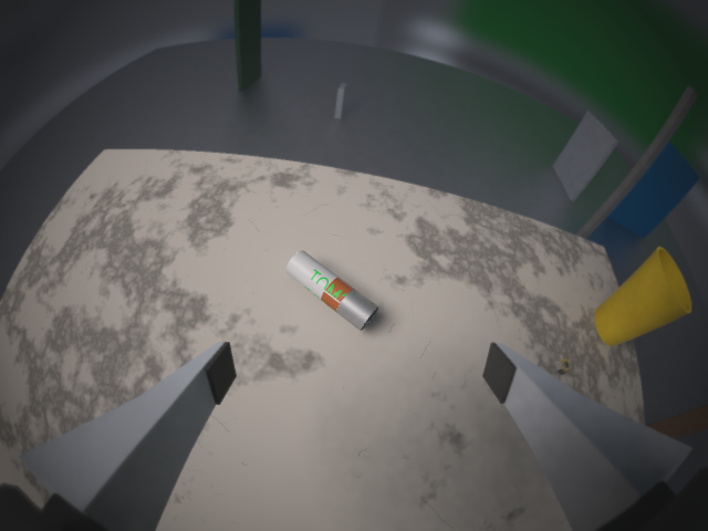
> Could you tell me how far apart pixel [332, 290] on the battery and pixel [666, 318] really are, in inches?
12.2 inches.
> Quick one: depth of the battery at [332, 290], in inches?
7.4 inches.
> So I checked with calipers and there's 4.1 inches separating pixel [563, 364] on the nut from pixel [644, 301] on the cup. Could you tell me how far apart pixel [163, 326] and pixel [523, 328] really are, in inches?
11.7 inches.
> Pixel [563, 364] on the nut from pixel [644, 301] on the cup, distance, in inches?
4.1 inches.
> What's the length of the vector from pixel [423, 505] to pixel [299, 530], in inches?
3.2 inches.
